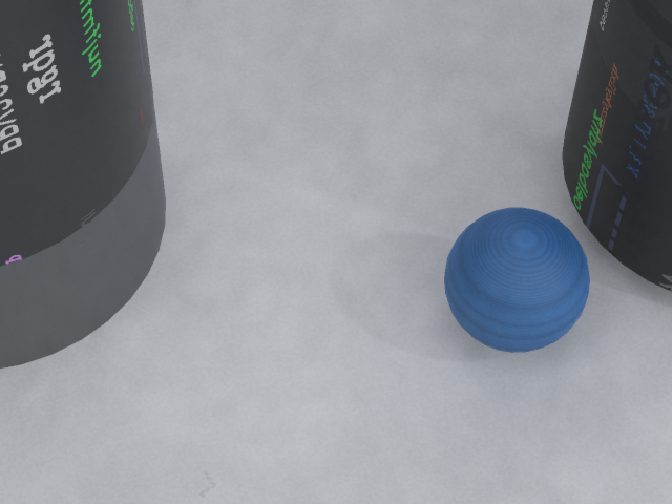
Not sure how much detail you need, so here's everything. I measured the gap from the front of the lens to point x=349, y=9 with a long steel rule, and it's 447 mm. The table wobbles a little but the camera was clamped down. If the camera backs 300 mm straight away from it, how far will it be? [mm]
747 mm.
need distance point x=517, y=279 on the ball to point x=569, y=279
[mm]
13 mm.
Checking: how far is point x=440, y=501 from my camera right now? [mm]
361 mm.
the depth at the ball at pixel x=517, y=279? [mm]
358 mm.
